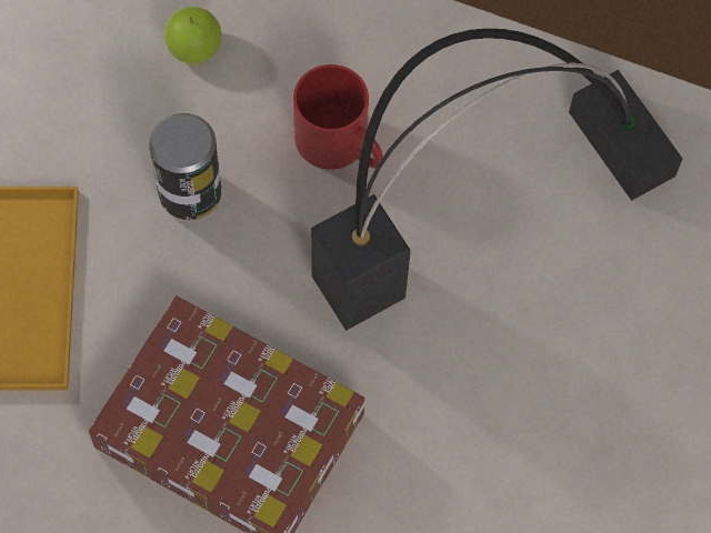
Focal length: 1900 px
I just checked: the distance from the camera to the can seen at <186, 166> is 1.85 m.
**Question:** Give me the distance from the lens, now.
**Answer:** 1.85 m.

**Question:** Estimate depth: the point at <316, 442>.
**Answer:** Roughly 1.81 m.

